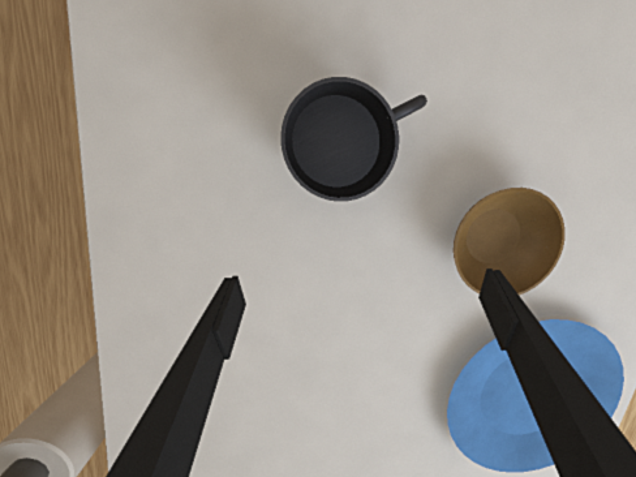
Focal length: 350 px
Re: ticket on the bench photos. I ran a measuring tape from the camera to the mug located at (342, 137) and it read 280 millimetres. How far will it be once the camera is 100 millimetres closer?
180 millimetres.
